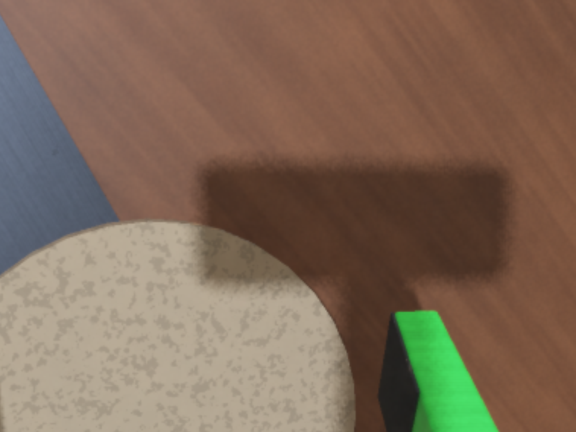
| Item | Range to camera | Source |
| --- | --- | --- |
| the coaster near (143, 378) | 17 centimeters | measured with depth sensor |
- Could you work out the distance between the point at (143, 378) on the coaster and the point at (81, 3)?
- 8.7 centimeters
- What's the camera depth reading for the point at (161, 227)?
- 16.6 centimeters
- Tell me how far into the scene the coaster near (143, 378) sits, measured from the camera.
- 17 centimeters
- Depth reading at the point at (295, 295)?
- 17.9 centimeters
